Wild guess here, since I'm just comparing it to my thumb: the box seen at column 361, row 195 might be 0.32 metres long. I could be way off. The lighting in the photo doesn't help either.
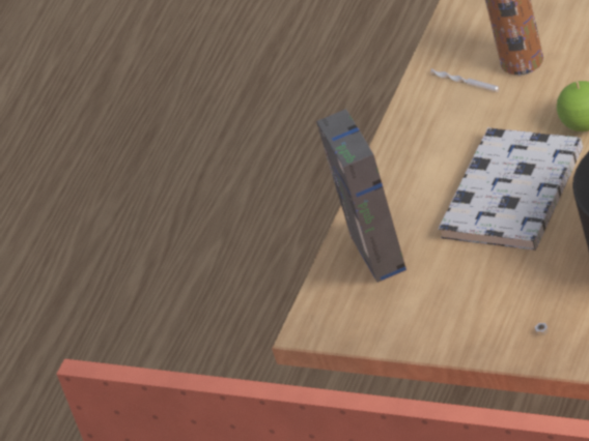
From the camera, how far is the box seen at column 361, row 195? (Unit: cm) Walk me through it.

Real size ≈ 20.2 cm
Opposite edges: (337, 113), (386, 278)
Size in pixels = √((386 - 337)² + (278 - 113)²) = 172 px
Focal length ≈ 3110 px
Distance from the camera = focal length × real size / size in pixels = 3110 × 20.2 / 172 = 365.2 cm
